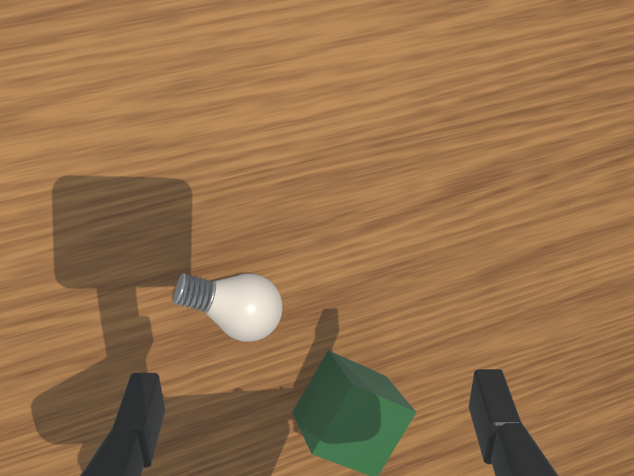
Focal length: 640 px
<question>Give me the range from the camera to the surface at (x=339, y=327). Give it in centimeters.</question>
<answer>approximately 31cm</answer>
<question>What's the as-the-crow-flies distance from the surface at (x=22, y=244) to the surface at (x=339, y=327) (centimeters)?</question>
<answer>approximately 14cm</answer>
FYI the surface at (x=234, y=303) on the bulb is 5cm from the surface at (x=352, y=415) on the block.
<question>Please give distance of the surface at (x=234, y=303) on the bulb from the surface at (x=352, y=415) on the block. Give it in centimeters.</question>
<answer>5cm</answer>
